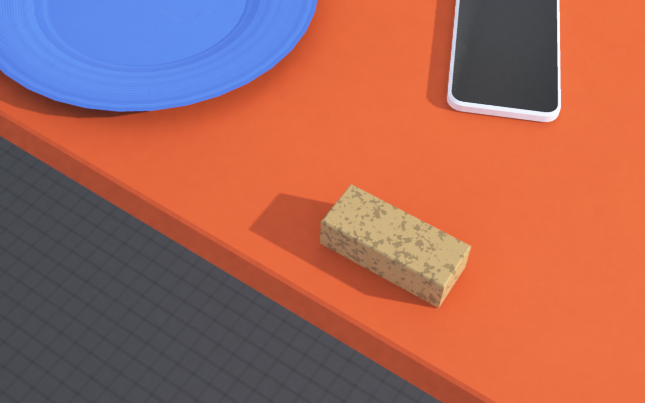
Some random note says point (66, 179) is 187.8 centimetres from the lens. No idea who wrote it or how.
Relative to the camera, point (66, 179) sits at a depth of 167.4 centimetres.
